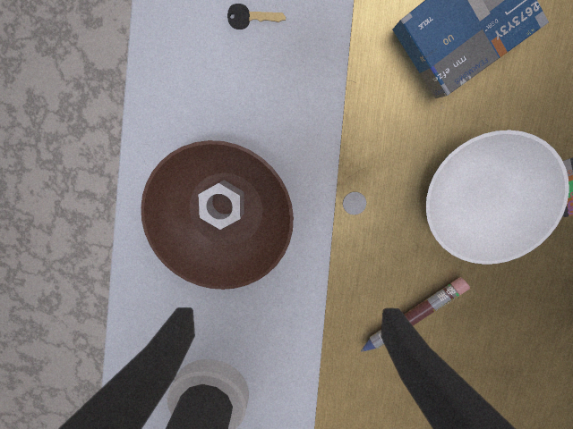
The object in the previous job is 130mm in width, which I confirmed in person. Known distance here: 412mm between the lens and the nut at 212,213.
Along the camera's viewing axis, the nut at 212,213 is 412mm out.
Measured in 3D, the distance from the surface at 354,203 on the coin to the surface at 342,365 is 249mm.
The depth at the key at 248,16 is 369mm.
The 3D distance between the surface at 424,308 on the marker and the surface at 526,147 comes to 231mm.
